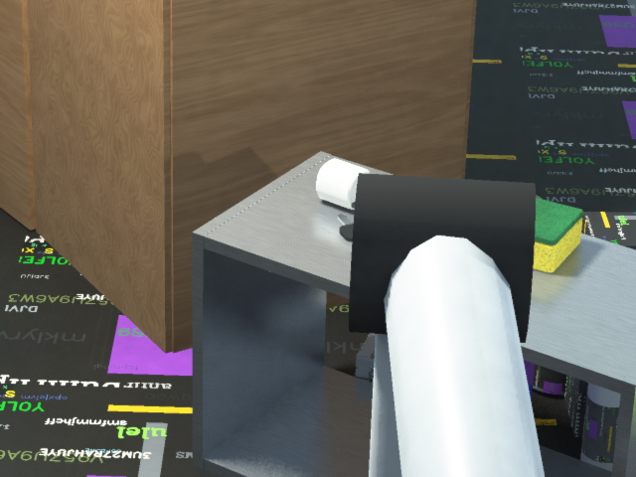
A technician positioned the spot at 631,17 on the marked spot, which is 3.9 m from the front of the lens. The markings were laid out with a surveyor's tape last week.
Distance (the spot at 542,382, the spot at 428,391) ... 1.1 m.
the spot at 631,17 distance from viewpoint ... 3.9 m.
